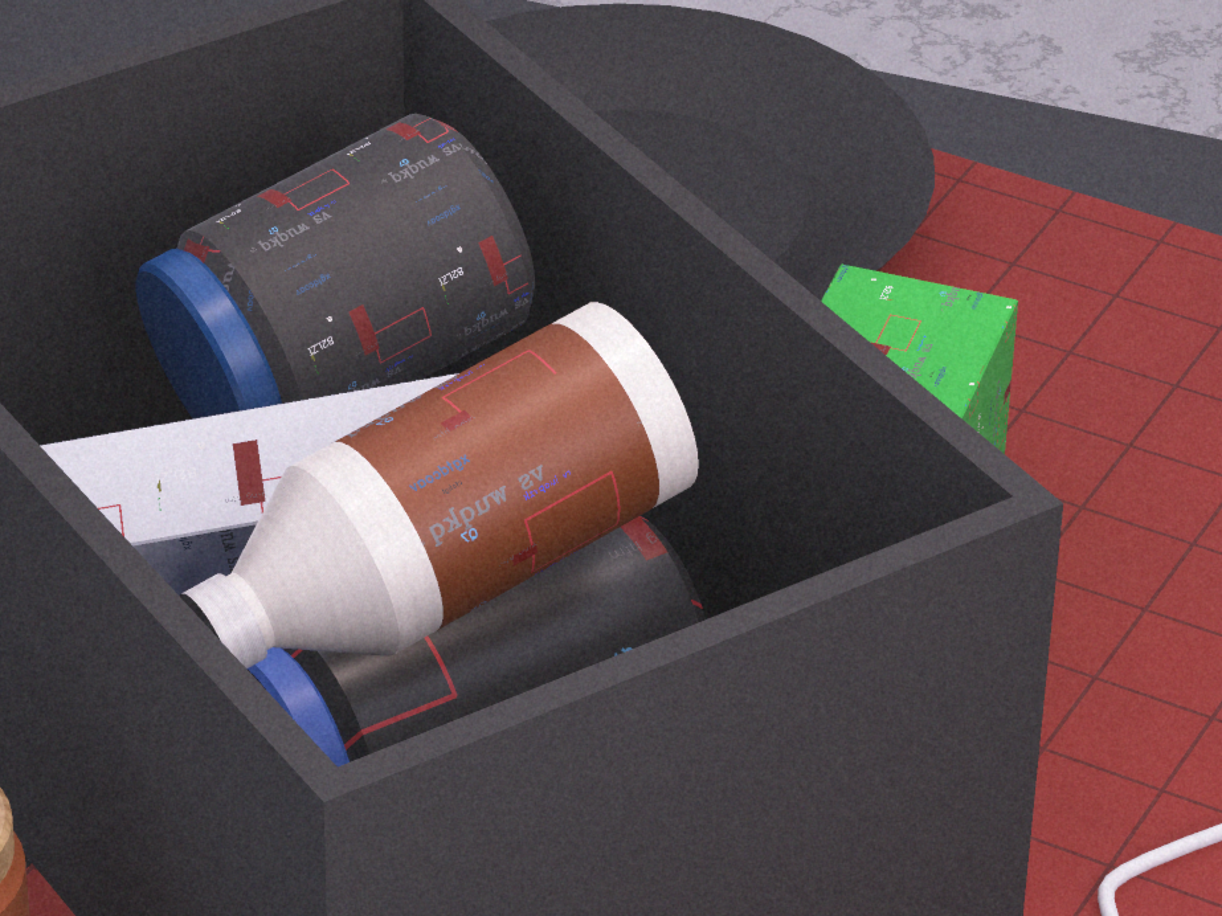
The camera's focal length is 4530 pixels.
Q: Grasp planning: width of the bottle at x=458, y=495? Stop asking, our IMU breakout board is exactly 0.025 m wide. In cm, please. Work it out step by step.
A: Depth ≈ 140.4 cm
Opposite edges: (384, 414), (488, 600)
Size in the image = √((488 - 384)² + (600 - 414)²) = 213 px
Physical size = depth × size in the image / focal length = 140.4 × 213 / 4530 = 6.6 cm
